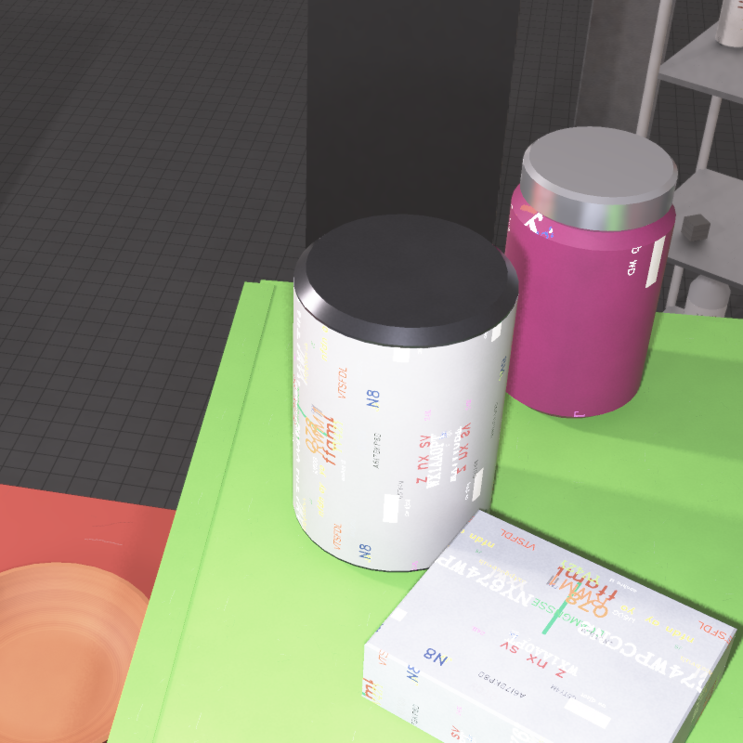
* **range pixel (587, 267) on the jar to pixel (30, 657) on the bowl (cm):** 47
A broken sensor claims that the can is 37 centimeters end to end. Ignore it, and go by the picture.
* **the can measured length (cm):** 13
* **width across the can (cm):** 7
